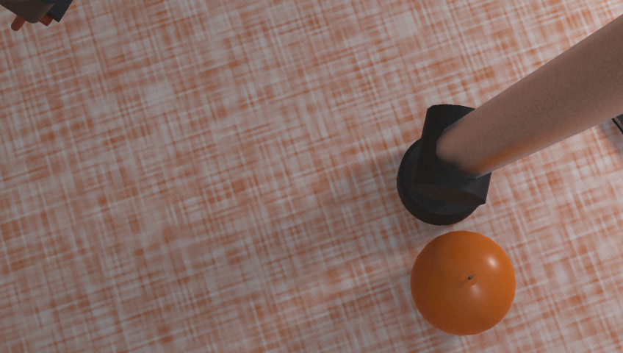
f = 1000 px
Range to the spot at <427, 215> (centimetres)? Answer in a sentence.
The spot at <427, 215> has a depth from the camera of 81.8 cm.
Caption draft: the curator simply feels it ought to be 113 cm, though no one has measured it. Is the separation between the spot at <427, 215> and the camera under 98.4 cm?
Yes.
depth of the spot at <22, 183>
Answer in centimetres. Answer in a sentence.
The distance between the lens and the spot at <22, 183> is 86 cm.
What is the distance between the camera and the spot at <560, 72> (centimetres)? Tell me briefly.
The camera depth at the spot at <560, 72> is 51.8 cm.
